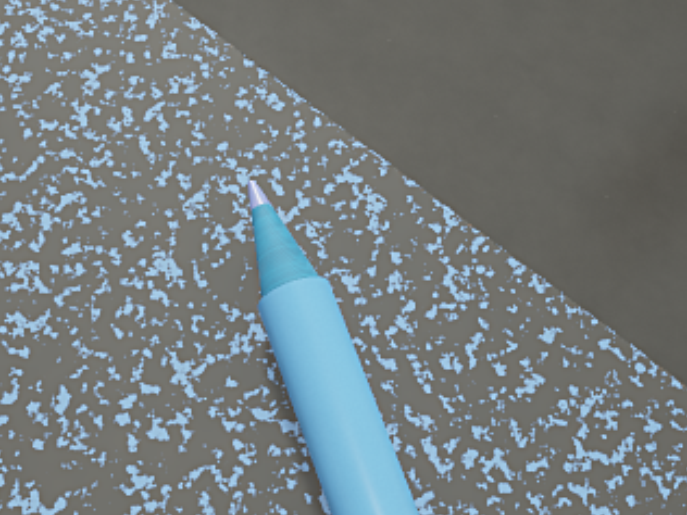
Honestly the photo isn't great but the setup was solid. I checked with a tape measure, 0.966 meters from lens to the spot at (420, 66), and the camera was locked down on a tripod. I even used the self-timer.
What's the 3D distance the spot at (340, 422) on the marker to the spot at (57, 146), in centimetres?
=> 9.5 centimetres
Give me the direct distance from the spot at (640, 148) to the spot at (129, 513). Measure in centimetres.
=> 93.2 centimetres
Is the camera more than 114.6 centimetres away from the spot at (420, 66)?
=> No
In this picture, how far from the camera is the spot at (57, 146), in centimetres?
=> 17.6 centimetres
